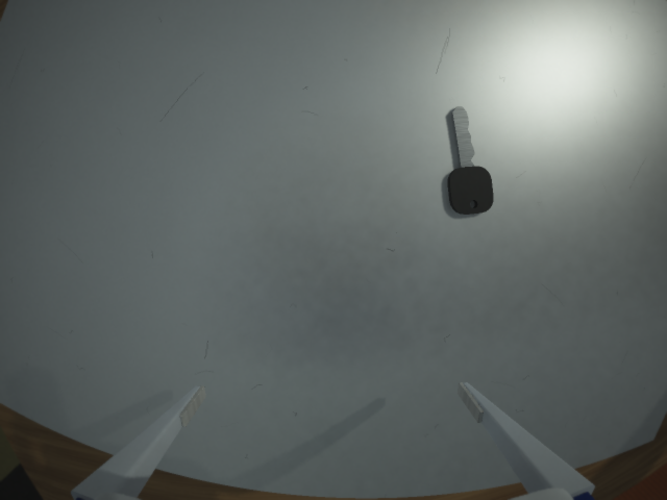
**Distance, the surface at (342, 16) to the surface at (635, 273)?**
234 millimetres

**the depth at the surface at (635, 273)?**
159 millimetres

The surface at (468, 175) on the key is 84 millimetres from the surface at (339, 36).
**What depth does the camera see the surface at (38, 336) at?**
146 millimetres

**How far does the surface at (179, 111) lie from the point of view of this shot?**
133 millimetres

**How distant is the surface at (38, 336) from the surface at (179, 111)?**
161 millimetres

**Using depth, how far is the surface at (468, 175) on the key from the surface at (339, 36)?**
84 millimetres

